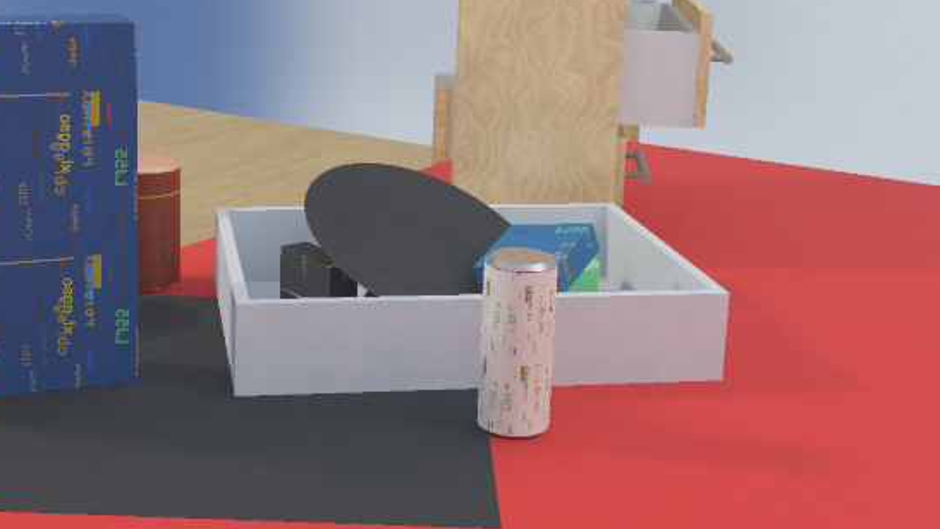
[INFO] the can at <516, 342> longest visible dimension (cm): 13.9
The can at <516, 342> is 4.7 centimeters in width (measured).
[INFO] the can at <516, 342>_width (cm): 4.7
